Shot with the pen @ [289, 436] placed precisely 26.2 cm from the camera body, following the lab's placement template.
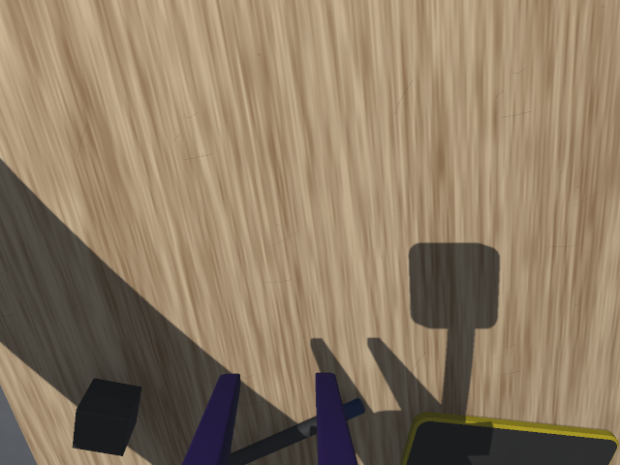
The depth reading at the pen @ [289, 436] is 26.2 cm.
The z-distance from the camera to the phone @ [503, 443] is 26.8 cm.
